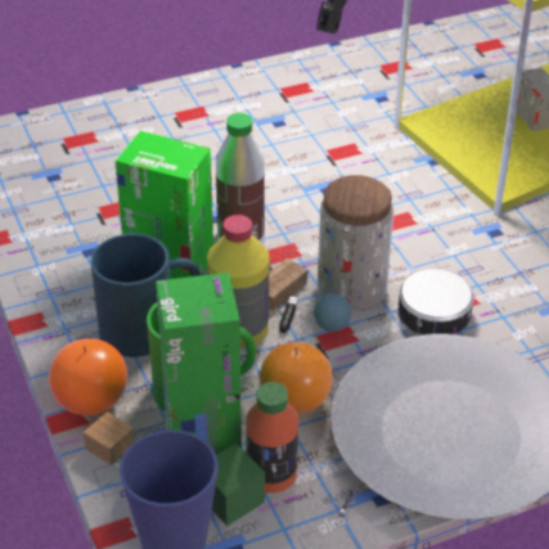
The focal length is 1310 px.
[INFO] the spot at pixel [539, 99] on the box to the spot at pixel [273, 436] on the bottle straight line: 69 cm
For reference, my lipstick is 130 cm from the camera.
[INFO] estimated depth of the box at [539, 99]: 173 cm
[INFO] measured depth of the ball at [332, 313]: 146 cm
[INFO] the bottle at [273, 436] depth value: 126 cm
